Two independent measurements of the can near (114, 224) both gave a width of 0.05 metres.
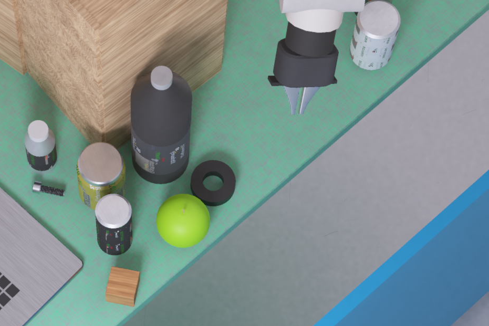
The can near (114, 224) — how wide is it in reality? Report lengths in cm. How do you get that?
True size = 5.0 cm, as given
So the width is 5.0 cm.
